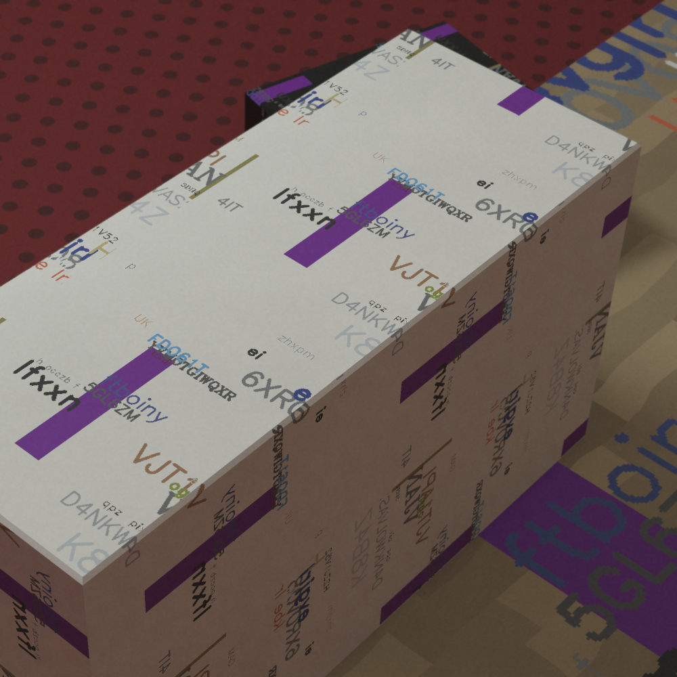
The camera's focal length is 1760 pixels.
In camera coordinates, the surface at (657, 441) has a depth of 0.44 m.
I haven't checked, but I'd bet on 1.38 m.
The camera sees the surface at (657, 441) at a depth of 0.44 m.
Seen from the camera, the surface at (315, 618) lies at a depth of 0.37 m.
